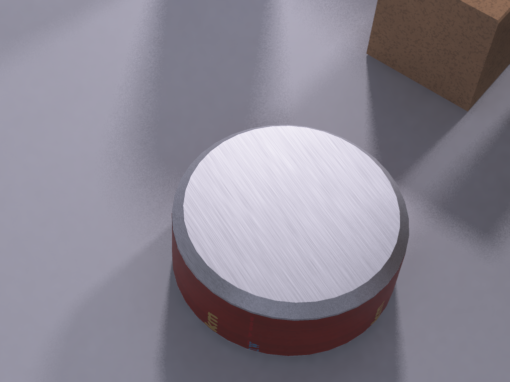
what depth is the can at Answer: It's roughly 35.1 cm from the lens.
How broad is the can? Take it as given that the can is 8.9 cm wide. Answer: That's given as 8.9 cm.
